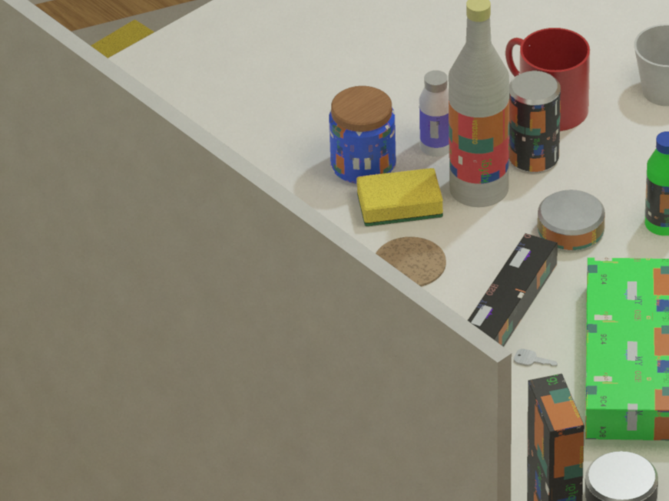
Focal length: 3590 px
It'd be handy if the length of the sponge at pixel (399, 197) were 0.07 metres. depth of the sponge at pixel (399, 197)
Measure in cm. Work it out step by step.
True span ≈ 10.4 cm
Opposite edges: (359, 202), (440, 192)
Span in the image = √((440 - 359)² + (202 - 192)²) = 82 px
Depth = focal length × true span / span in the image = 3590 × 10.4 / 82 = 455.3 cm
